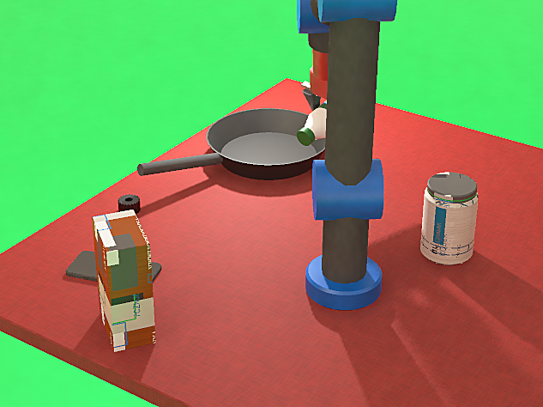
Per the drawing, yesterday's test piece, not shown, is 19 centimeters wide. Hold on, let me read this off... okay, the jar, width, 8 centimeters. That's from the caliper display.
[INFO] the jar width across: 8 centimeters
